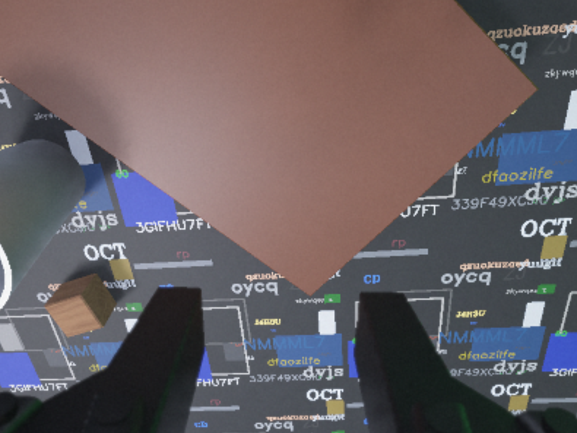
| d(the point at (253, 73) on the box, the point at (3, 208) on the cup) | 0.133 metres |
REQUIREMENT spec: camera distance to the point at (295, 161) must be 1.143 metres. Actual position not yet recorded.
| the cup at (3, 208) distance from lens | 0.199 metres |
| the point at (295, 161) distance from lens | 0.228 metres |
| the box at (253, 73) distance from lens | 0.207 metres |
